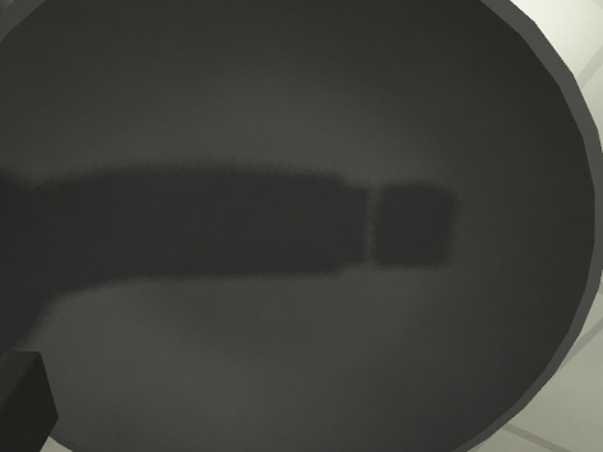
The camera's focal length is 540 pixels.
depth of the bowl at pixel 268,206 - 0.136 meters
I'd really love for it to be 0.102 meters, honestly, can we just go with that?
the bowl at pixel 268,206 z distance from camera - 0.136 meters
